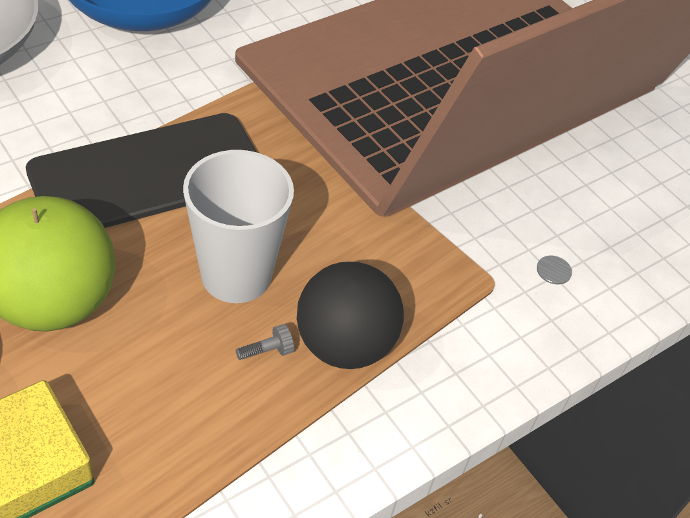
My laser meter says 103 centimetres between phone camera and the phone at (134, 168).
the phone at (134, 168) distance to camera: 103 centimetres
